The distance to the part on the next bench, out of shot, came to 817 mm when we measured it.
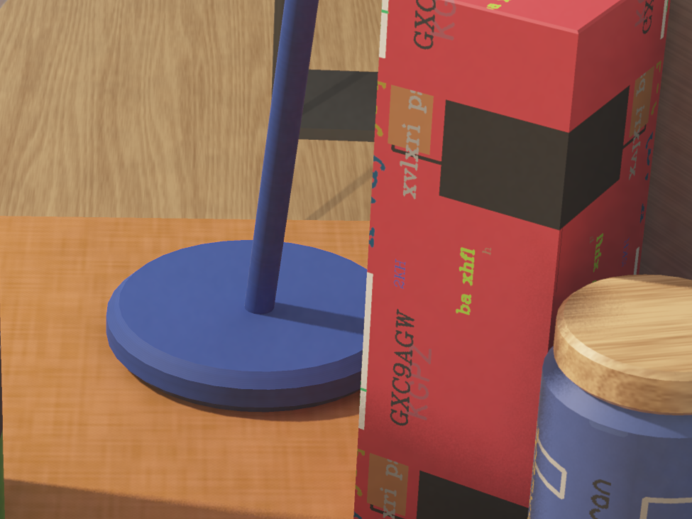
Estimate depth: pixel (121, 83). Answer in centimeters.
332.6 cm

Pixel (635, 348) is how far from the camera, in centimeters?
71.4 cm

